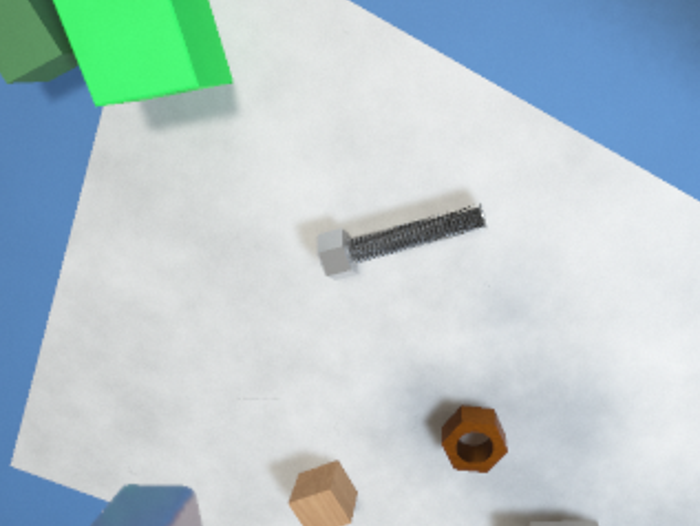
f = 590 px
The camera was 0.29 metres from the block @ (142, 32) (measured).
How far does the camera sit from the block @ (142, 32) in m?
0.29
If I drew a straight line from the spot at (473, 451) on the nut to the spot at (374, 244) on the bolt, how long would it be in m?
0.16
